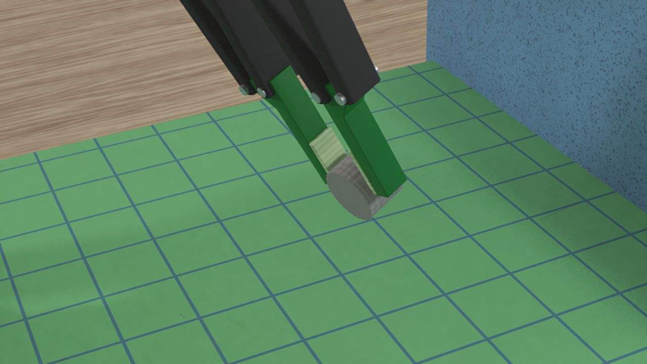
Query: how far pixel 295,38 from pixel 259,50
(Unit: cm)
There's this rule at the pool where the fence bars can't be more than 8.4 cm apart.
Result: 3.8
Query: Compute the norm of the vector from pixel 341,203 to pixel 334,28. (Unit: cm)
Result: 9.4
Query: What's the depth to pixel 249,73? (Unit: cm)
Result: 39.5
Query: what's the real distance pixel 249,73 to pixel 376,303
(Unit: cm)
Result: 23.9
